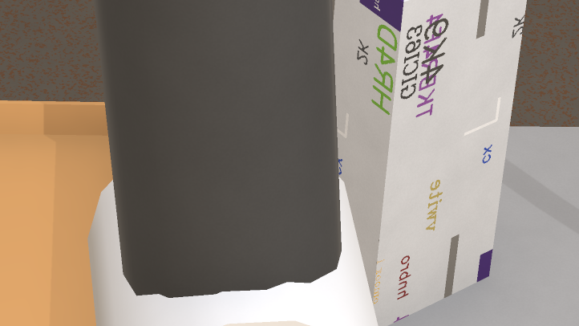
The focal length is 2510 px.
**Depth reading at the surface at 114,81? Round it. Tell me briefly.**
Close to 0.75 m.

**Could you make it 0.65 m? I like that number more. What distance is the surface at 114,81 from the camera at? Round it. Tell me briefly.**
Around 0.75 m.

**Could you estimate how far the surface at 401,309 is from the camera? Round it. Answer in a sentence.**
The camera is 1.05 m from the surface at 401,309.

